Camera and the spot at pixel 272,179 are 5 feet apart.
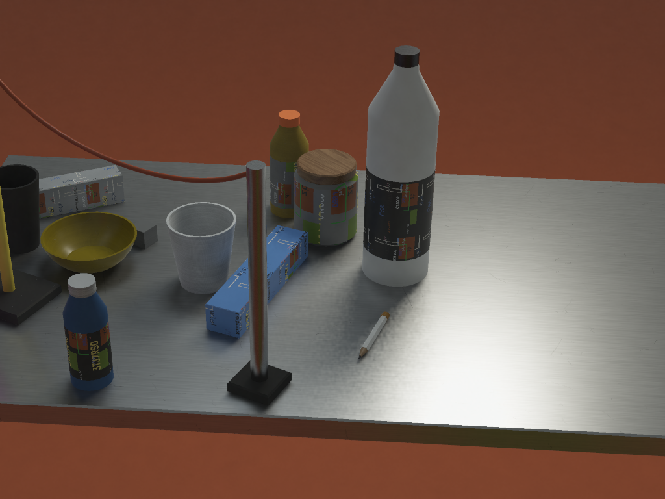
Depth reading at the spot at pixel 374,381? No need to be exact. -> 4 feet.
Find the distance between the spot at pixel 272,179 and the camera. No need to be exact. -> 5 feet.
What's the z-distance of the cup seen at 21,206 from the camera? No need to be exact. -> 5 feet.
